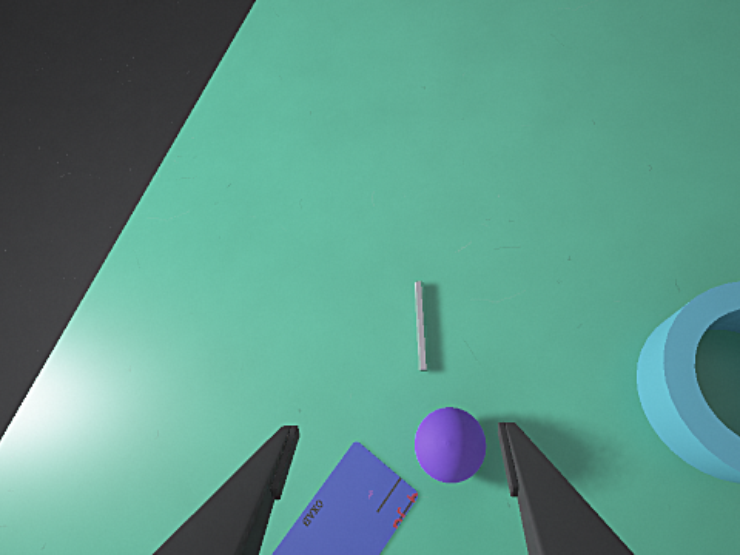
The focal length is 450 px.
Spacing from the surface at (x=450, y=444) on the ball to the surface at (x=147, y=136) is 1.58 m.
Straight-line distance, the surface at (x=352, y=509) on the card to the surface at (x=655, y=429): 0.19 m.
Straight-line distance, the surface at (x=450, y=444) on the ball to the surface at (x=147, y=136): 1.58 m.
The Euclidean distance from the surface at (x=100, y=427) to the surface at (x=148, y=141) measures 1.38 m.
